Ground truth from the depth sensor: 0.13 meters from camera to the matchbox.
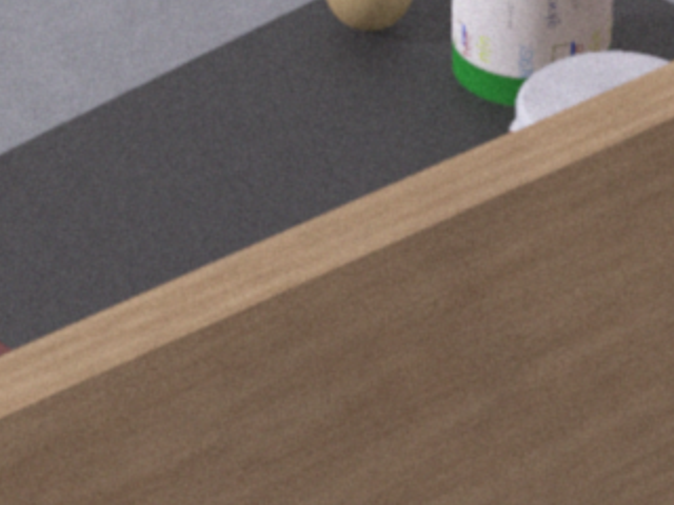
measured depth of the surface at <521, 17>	2.11 meters
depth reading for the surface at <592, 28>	2.12 meters
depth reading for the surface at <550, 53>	2.12 meters
